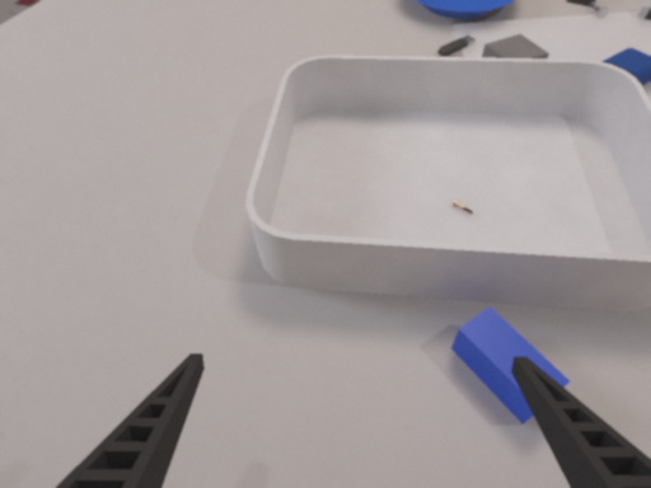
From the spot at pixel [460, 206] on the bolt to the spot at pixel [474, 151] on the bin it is 7.1cm.
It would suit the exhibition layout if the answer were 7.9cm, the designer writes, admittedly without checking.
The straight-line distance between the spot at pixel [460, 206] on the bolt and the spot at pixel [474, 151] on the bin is 7.1cm.
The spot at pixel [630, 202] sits 34cm from the camera.
